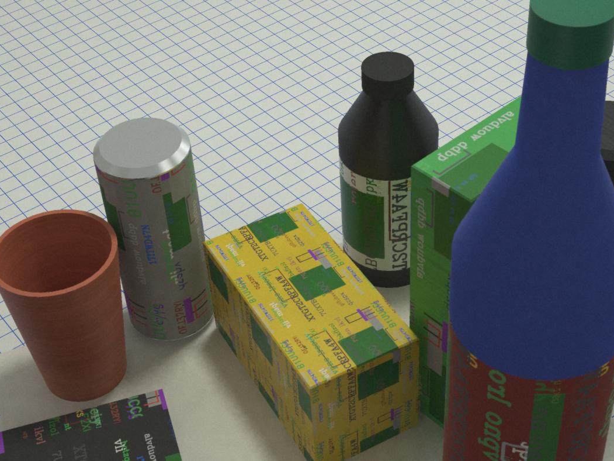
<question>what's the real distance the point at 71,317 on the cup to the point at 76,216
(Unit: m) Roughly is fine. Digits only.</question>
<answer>0.06</answer>
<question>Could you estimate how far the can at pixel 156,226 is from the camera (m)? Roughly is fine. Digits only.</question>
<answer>0.62</answer>
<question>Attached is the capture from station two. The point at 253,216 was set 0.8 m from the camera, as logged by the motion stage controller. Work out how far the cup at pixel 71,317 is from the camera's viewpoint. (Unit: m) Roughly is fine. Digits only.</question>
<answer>0.62</answer>
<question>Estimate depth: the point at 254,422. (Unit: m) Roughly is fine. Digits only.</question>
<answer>0.66</answer>
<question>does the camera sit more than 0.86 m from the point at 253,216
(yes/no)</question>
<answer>No</answer>
